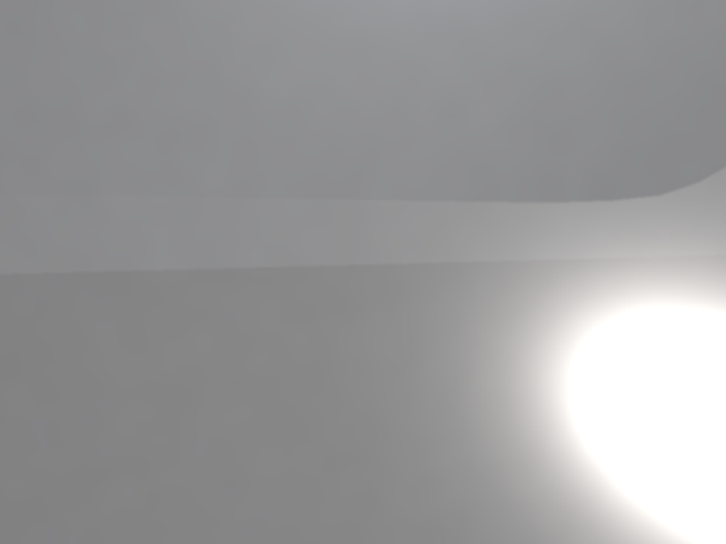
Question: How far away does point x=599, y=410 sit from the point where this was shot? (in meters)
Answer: 0.013m

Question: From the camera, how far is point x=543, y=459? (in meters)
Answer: 0.014m

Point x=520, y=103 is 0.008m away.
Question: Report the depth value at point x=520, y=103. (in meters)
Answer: 0.008m

